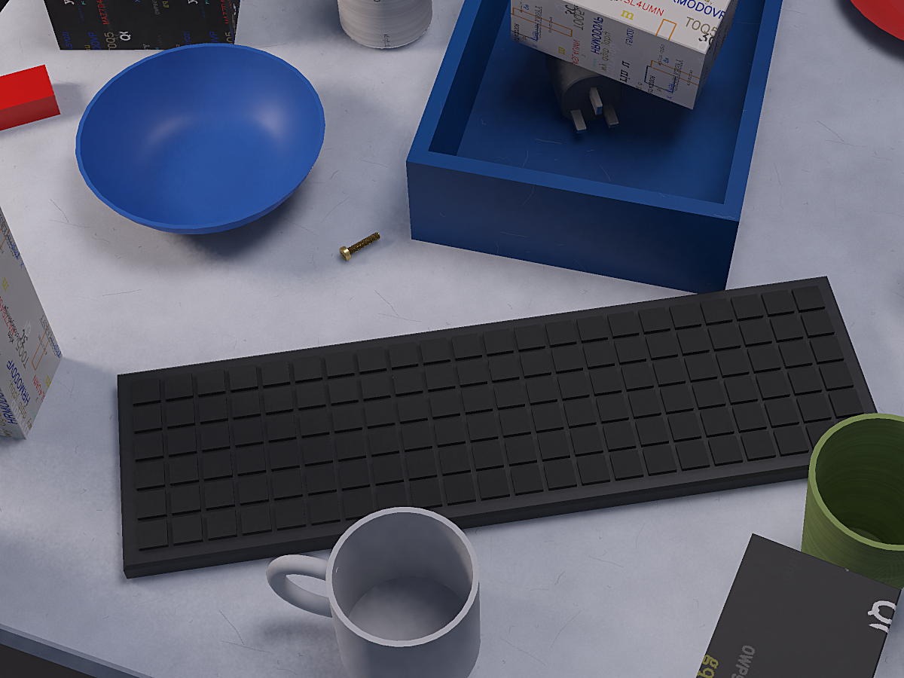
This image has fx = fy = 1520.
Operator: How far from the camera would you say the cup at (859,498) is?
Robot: 32.3 in.
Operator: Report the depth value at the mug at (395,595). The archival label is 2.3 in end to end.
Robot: 32.4 in.
